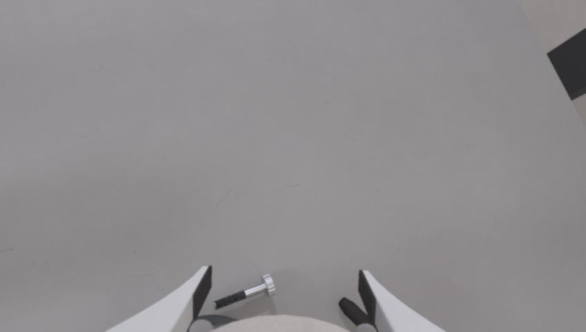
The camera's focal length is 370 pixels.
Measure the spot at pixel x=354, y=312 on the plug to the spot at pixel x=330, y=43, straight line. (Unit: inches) 8.9 inches
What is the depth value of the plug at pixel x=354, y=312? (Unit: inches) 9.7 inches
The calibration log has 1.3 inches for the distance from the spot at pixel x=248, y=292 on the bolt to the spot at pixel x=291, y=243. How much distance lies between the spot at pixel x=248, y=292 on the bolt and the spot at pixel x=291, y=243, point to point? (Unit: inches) 1.3 inches
